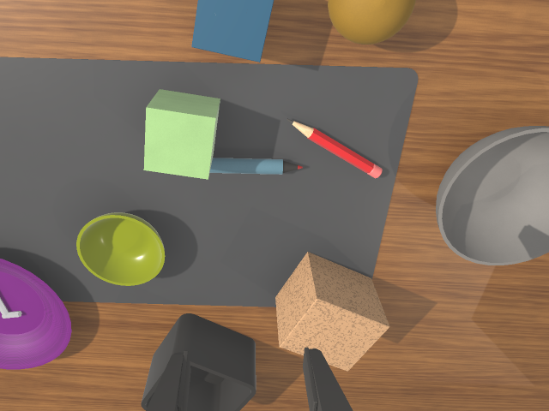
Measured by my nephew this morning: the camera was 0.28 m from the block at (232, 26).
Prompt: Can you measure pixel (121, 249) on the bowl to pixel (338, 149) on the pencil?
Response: Approximately 0.242 m.

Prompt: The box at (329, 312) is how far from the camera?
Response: Approximately 0.386 m.

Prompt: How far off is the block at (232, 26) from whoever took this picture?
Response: 0.28 m.

